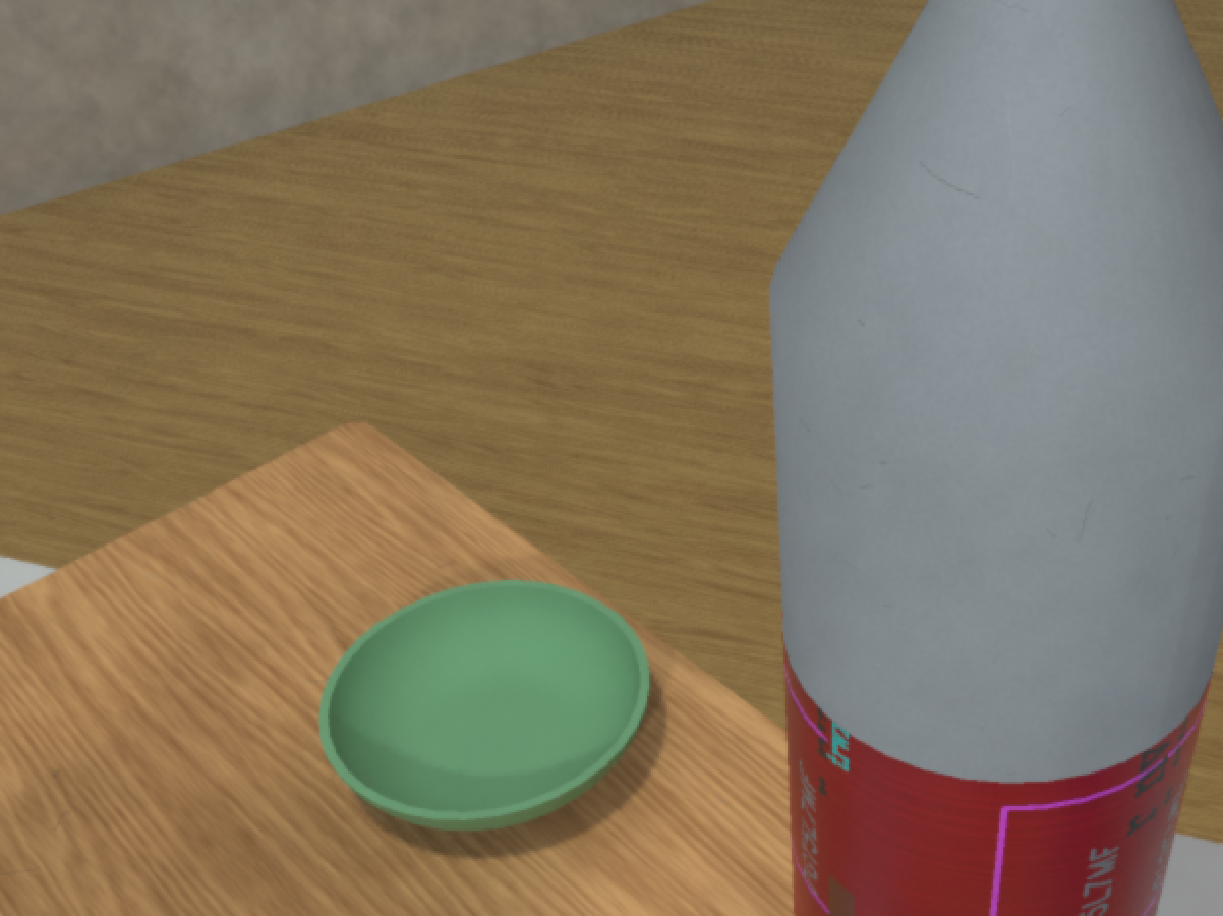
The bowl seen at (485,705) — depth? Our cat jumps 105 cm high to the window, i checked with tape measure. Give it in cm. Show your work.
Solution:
Real size ≈ 10.3 cm
Edges: (329, 758), (644, 653)
Apparent size = √((644 - 329)² + (758 - 653)²) = 332 px
Focal length ≈ 1510 px
Depth = focal length · real size / apparent size = 1510 · 10.3 / 332 = 46.8 cm
